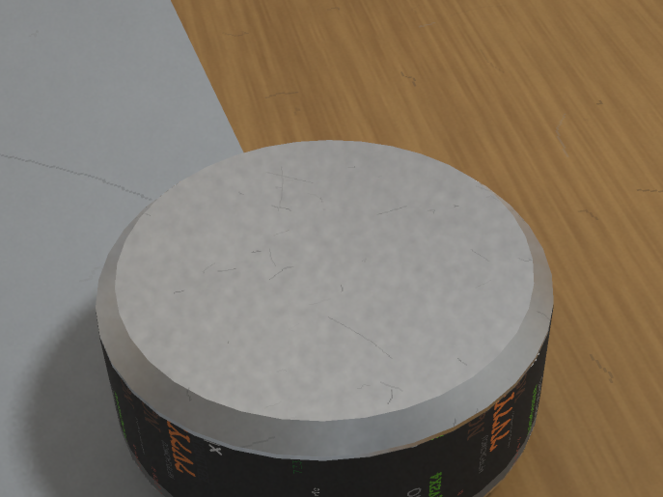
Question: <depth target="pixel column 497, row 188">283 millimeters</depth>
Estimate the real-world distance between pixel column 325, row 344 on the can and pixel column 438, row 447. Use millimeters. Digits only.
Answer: 26

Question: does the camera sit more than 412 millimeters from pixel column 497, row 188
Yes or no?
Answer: No

